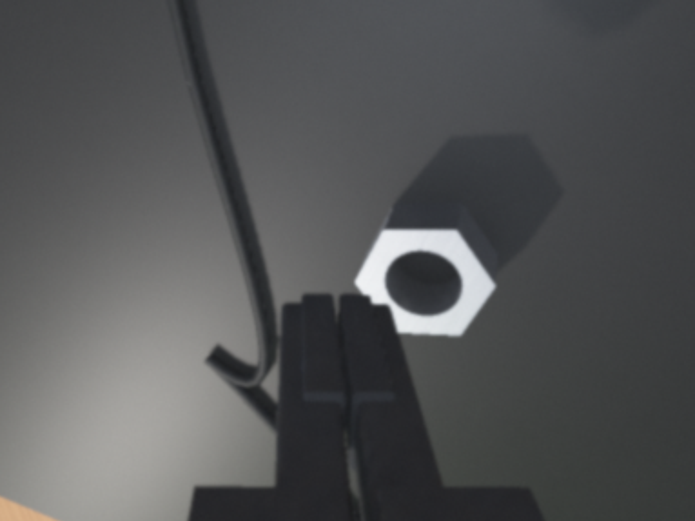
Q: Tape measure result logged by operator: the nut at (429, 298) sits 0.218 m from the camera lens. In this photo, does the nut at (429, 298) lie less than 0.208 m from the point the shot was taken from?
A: no
